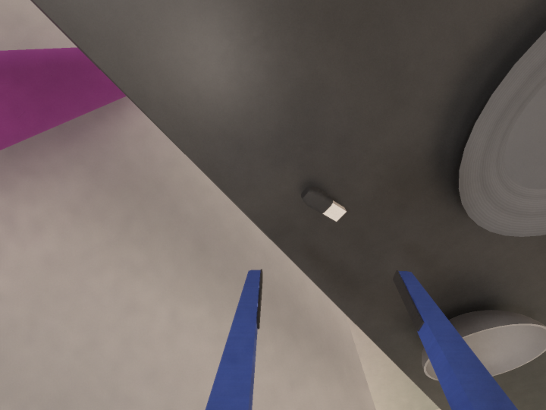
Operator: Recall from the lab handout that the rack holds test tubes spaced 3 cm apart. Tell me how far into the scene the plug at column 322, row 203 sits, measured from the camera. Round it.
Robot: roughly 20 cm
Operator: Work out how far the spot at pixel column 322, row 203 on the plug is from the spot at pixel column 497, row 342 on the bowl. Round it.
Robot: roughly 37 cm
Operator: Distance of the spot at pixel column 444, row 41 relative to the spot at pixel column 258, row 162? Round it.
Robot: roughly 14 cm
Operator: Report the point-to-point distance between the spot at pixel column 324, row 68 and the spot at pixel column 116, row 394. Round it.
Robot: roughly 40 cm
